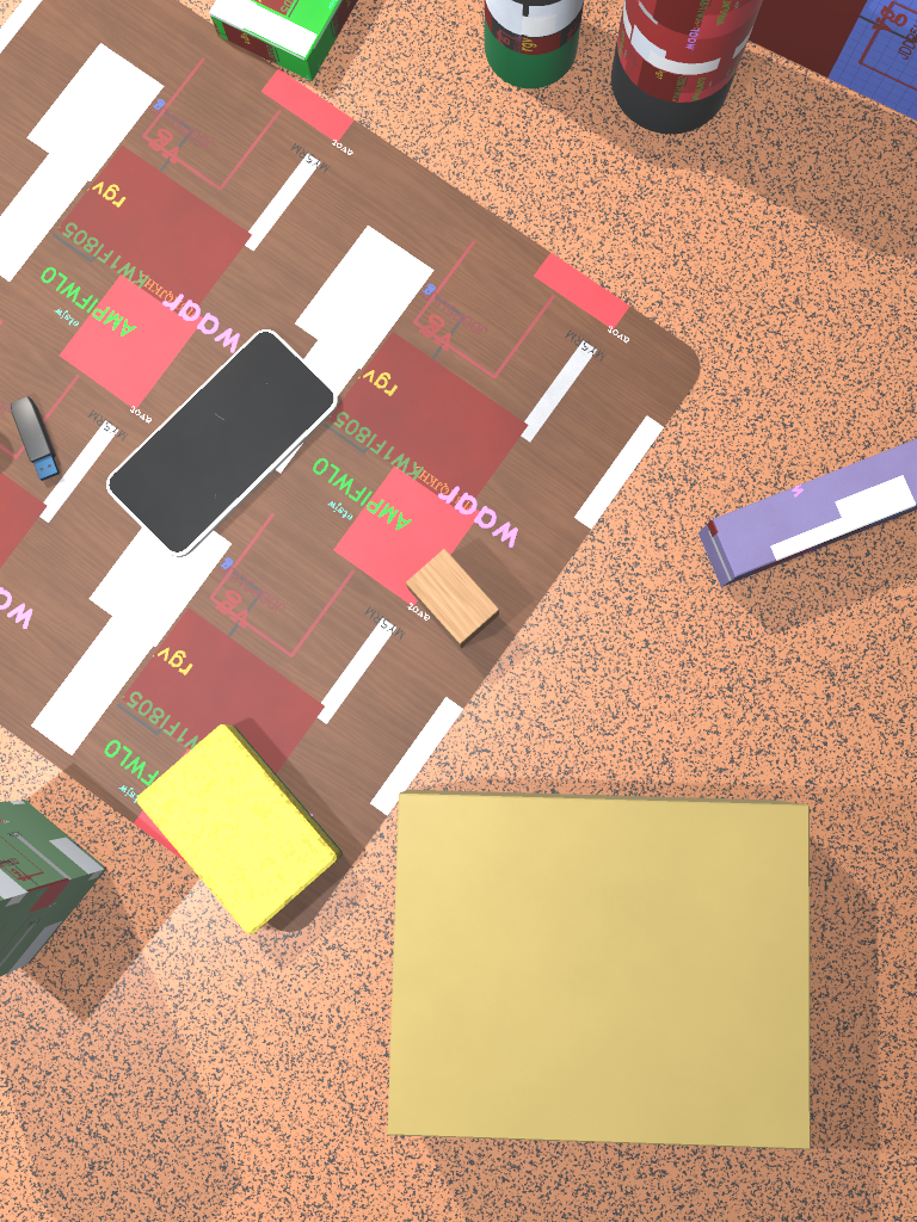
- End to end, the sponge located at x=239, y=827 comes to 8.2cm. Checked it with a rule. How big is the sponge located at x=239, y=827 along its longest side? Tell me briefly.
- The overall length of the sponge located at x=239, y=827 works out to 8.2cm.
